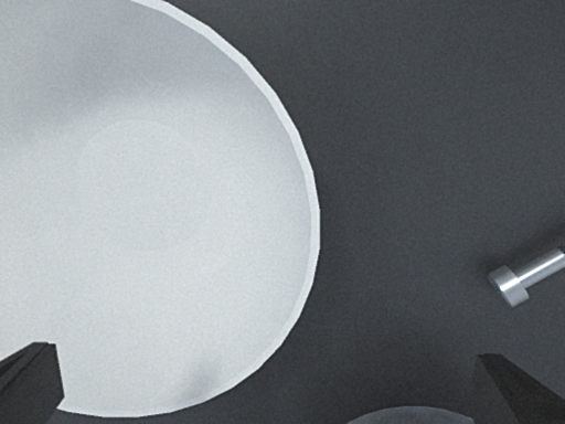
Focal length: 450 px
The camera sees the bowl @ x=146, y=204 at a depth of 22 cm.
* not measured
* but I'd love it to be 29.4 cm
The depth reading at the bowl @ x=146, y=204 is 22 cm.
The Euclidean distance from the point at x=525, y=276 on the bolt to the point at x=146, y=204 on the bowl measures 18.7 cm.
